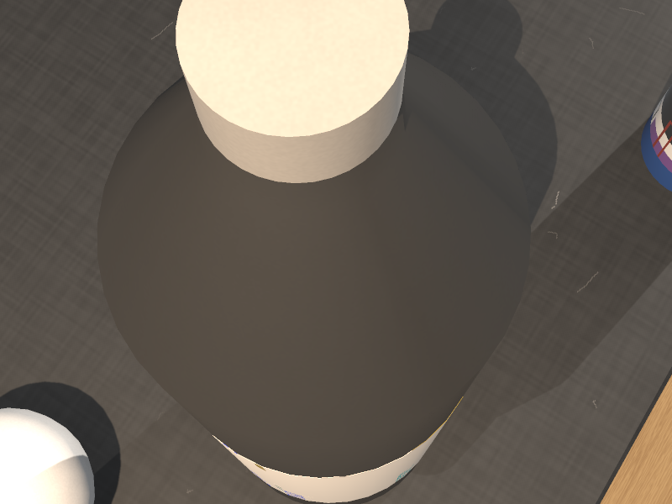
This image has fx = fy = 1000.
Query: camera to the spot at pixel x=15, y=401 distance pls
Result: The depth is 0.428 m.
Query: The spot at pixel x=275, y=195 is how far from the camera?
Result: It's 0.144 m away.
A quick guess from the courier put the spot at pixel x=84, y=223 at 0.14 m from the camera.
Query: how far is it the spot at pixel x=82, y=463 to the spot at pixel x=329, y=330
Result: About 0.243 m, straight-line.
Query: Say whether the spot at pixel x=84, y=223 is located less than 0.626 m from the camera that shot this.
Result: Yep
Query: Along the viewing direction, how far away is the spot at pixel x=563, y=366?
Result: The spot at pixel x=563, y=366 sits about 0.429 m away.
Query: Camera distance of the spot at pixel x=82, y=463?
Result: It's 0.381 m away.
